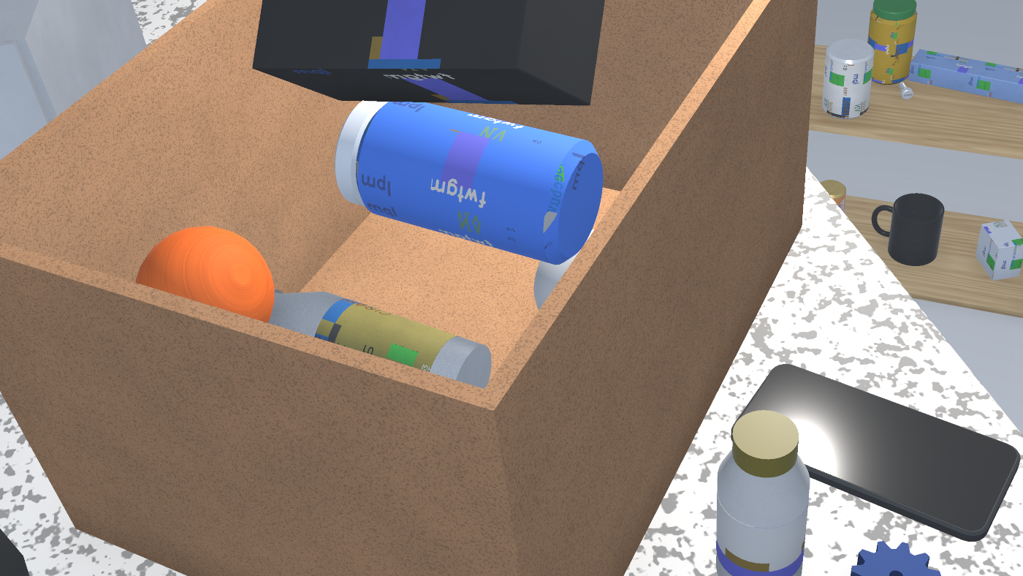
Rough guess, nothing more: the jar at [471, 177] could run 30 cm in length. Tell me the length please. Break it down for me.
Depth ~ 71.1 cm
Endpoints: (336, 144), (597, 209)
Apparent size = sqrt((597 - 336)**2 + (209 - 144)**2) = 269 px
Focal length ~ 1210 px
Physical size = depth * apparent size / focal length = 71.1 * 269 / 1210 = 15.8 cm
